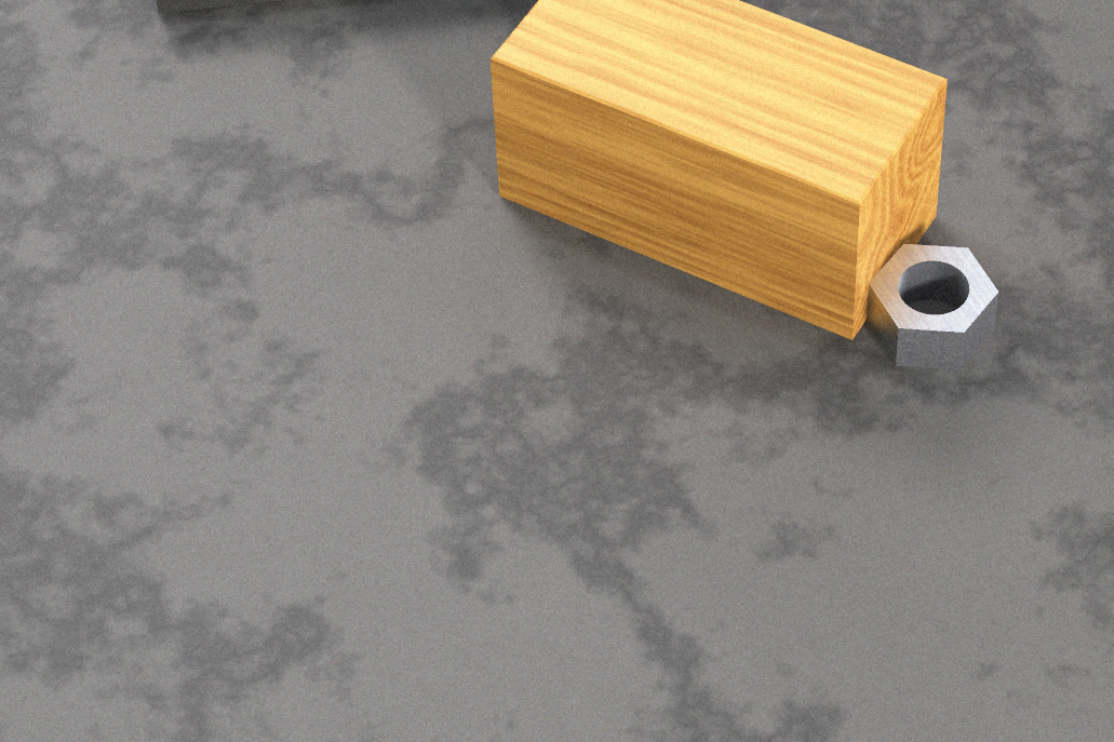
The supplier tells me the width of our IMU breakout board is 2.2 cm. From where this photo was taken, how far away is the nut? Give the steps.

Actual size: about 2.9 cm
Edge pixels: (868, 302), (995, 311)
Size in the image = sqrt((995 - 868)^2 + (311 - 302)^2) = 127 px
Focal length: about 3340 px
Distance = focal length * actual size / size in the image = 3340 * 2.9 / 127 = 76.3 cm
